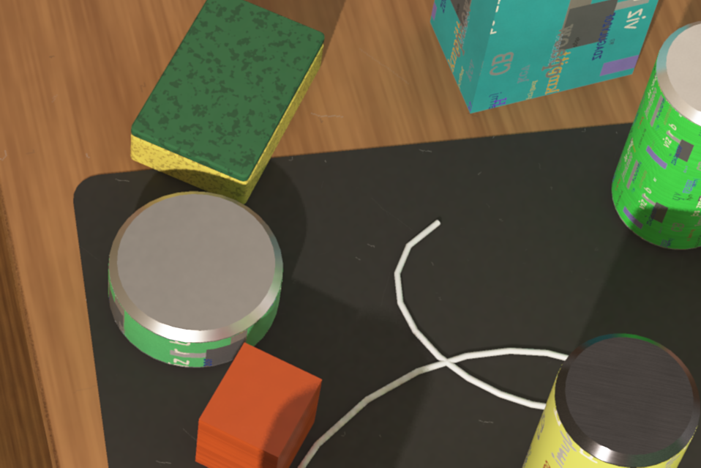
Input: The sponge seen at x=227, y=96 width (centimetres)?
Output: ~6.9cm.
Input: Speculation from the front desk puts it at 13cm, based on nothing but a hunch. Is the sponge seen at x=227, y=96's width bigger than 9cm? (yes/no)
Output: No.
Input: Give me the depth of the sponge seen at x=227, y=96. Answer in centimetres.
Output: ~116.3cm.
